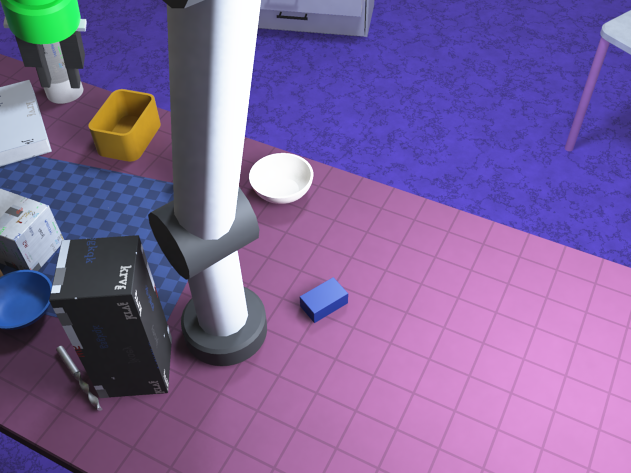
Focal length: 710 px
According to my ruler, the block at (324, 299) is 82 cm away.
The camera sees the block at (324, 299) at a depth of 82 cm.
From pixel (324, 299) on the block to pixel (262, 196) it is 18.1 cm.
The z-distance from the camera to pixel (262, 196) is 92.3 cm.
